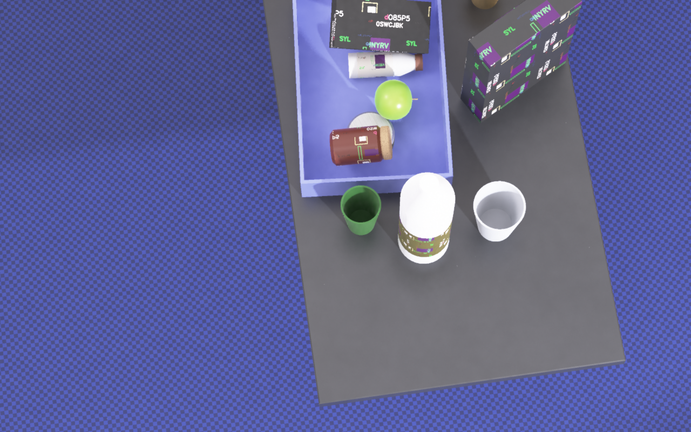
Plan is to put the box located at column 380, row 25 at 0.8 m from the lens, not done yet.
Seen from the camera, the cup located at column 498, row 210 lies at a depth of 3.16 m.
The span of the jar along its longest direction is 0.1 m.
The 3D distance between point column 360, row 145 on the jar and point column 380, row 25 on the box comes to 0.22 m.
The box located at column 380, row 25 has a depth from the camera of 3.16 m.
